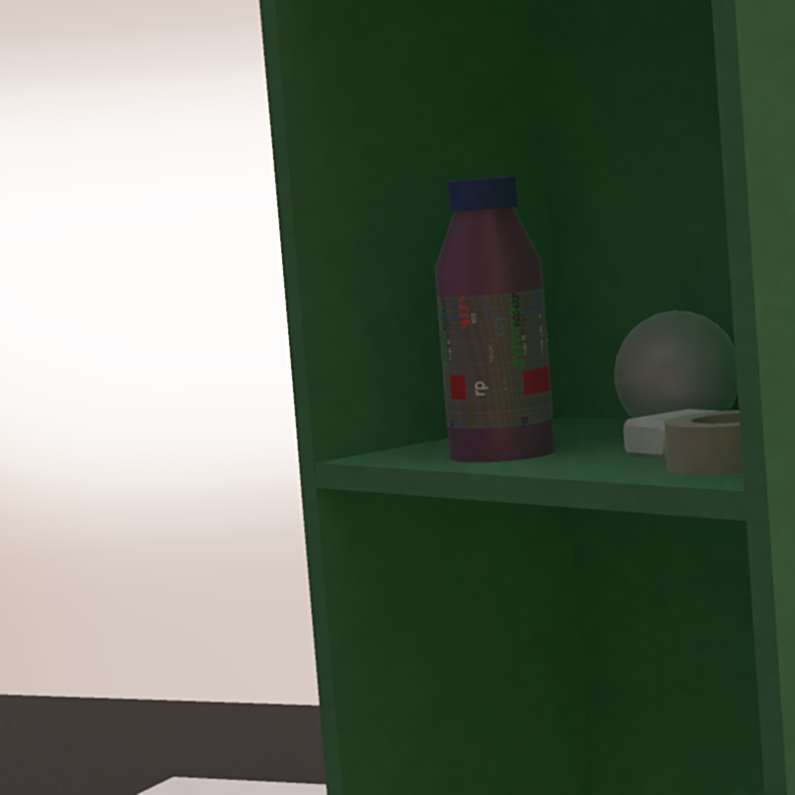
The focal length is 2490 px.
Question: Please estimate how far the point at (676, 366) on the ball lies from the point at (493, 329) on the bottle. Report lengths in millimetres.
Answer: From the point at (676, 366) on the ball to the point at (493, 329) on the bottle it is 83 millimeters.

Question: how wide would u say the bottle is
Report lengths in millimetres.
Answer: The width across the bottle works out to 46 millimeters.

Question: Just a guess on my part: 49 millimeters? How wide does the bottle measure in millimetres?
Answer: The physical width of the bottle comes out to 46 millimeters.

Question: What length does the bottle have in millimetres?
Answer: The true length of the bottle, not its pixel size, is 123 millimeters.

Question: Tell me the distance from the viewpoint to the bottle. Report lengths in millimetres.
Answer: The bottle is at a depth of 1076 millimeters.

